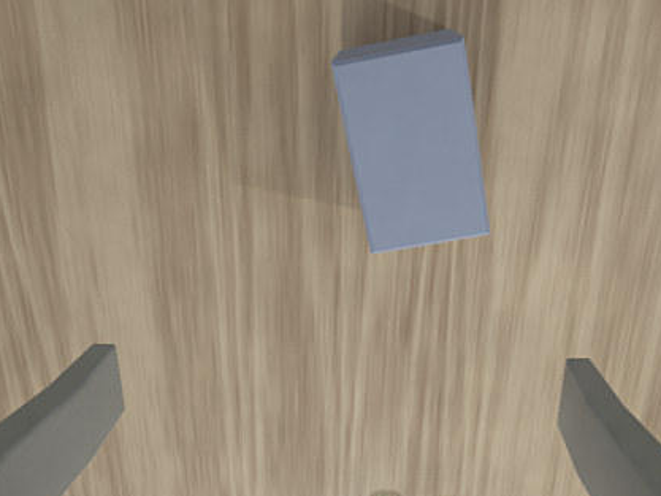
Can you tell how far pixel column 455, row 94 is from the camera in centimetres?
approx. 19 cm
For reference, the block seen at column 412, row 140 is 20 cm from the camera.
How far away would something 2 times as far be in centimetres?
40 cm
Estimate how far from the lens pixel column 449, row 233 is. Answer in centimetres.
approx. 21 cm
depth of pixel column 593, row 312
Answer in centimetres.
approx. 27 cm
